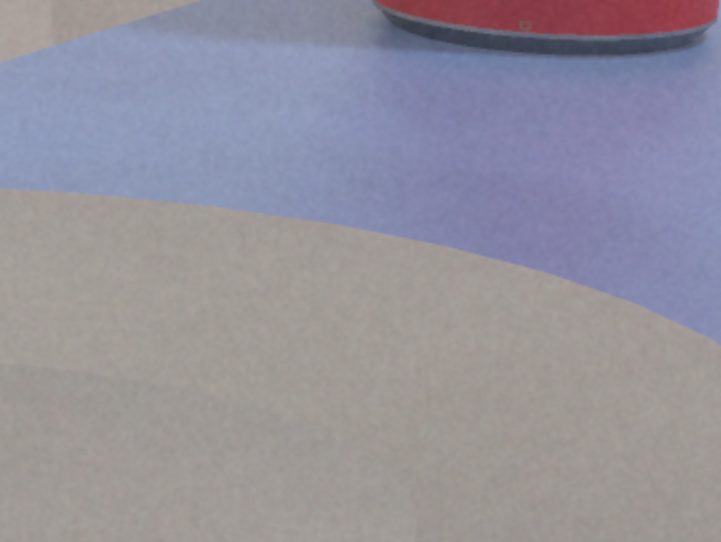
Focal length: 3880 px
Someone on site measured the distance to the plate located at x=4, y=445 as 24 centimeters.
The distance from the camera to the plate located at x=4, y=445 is 24 centimeters.
